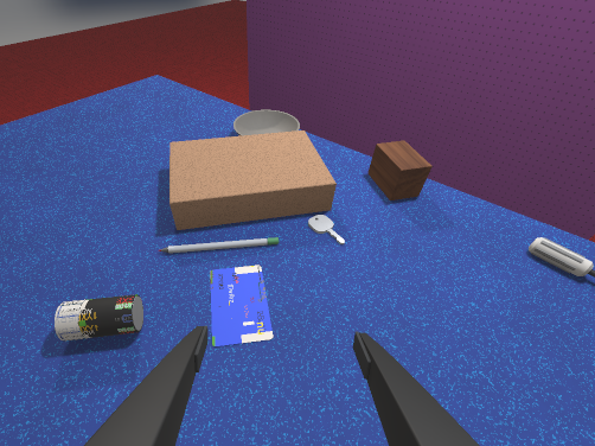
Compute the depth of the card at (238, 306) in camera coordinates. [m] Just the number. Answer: 0.289
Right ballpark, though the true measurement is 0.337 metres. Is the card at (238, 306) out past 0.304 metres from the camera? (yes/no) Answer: Yes
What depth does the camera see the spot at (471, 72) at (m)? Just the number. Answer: 0.781
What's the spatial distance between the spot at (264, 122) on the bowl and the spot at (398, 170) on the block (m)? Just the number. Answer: 0.3
